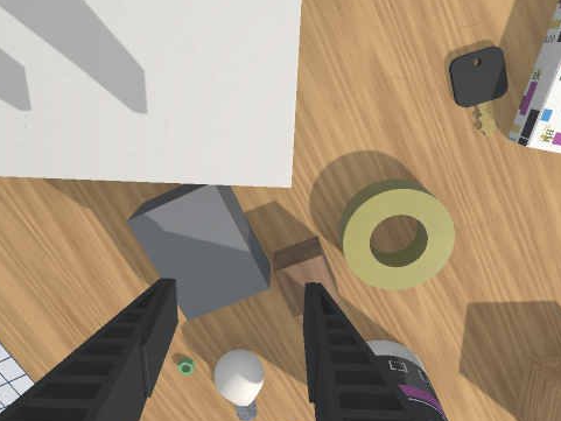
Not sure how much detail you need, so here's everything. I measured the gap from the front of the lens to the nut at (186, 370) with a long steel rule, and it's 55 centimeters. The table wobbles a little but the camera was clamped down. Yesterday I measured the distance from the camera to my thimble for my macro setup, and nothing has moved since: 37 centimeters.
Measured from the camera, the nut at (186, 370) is 55 centimeters away.
